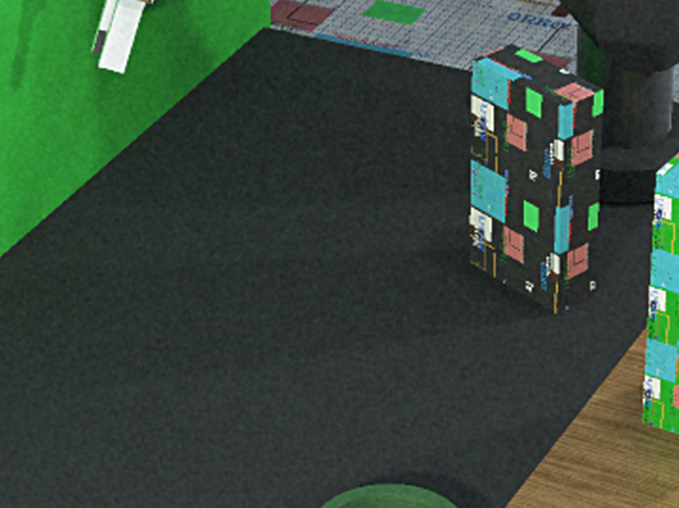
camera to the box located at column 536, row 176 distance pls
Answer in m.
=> Approx. 1.67 metres
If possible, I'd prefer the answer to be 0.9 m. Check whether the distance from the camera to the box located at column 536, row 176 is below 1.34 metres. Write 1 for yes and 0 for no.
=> 0
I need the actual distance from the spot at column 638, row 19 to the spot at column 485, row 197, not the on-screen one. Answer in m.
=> Approx. 0.17 metres
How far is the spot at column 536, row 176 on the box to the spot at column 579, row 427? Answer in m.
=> Approx. 0.18 metres
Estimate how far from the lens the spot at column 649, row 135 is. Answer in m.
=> Approx. 1.83 metres
